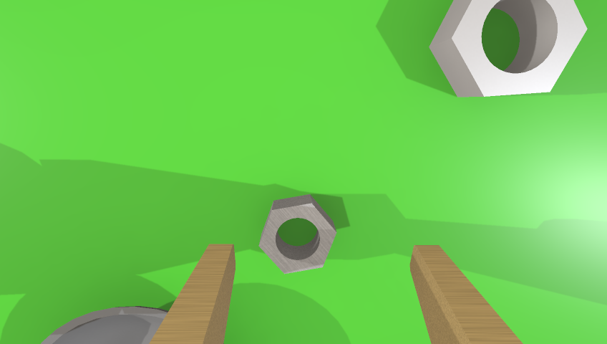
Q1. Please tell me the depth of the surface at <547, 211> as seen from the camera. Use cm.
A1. 15.2

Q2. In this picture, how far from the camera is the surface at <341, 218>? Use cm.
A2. 15.1

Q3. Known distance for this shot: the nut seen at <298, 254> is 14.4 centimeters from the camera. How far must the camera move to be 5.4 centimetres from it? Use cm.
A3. 9

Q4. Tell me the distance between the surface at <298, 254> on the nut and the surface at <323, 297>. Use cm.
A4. 2.7

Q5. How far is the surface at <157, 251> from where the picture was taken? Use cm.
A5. 15.1

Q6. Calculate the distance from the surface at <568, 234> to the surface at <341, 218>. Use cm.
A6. 9.6

